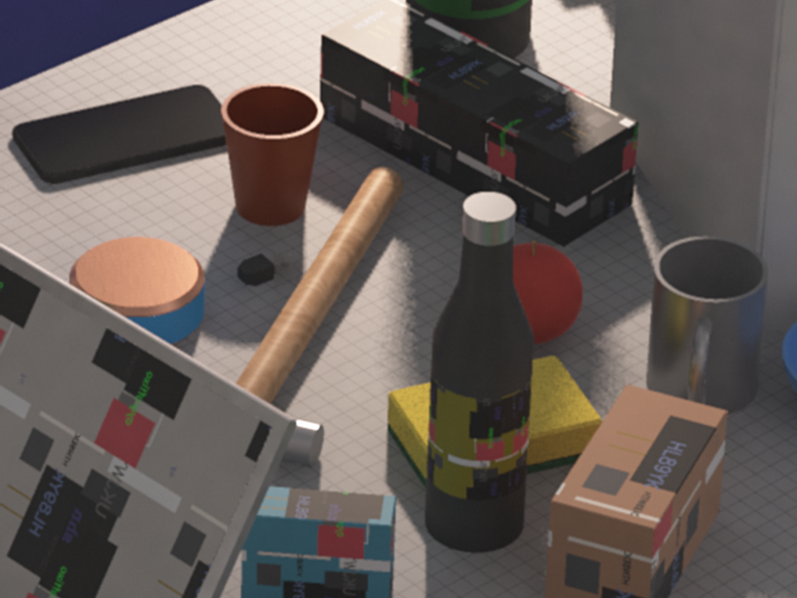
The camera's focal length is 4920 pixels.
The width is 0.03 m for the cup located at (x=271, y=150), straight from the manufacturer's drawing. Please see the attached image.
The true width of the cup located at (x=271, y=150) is 0.03 m.
